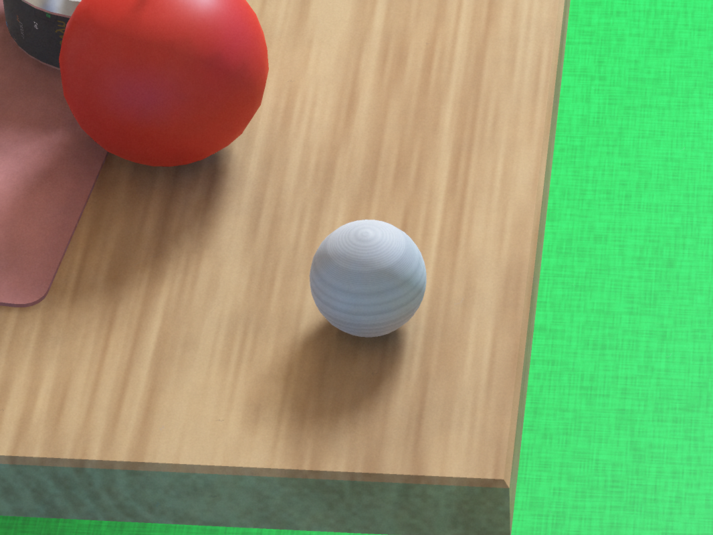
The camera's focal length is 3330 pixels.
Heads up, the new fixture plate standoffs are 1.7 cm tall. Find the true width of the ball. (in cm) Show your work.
Depth: about 112.4 cm
Opposite edges: (315, 252), (420, 304)
Apparent size = sqrt((420 - 315)^2 + (304 - 252)^2) = 117 px
Actual size = depth * apparent size / focal length = 112.4 * 117 / 3330 = 3.9 cm
